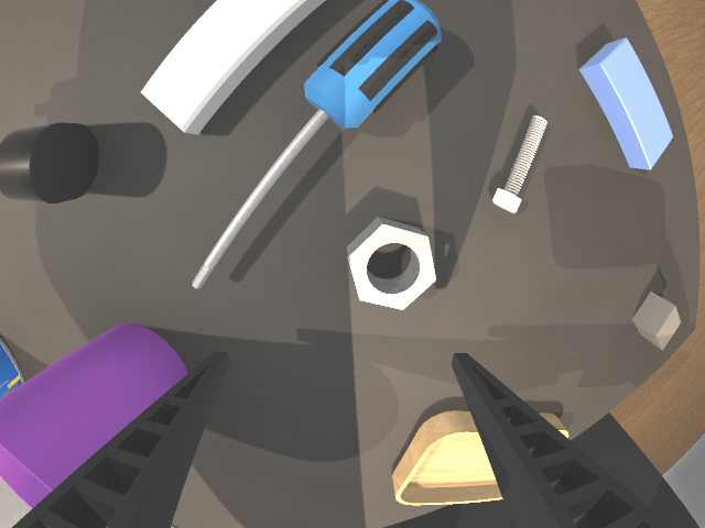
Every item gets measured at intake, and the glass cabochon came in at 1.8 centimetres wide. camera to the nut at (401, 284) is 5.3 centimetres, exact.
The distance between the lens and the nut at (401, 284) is 5.3 centimetres.
